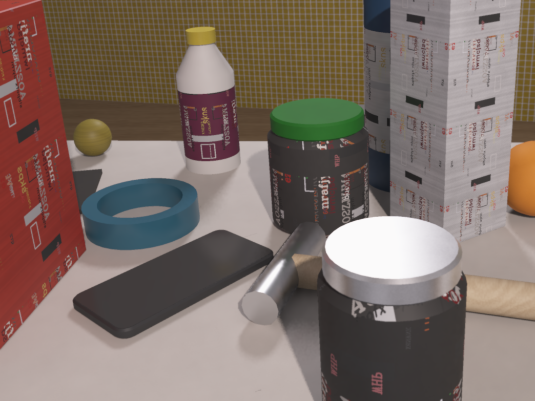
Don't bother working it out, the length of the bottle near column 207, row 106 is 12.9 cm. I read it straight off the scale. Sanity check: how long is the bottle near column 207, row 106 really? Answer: 12.9 cm.
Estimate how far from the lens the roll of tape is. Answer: 49.3 cm.
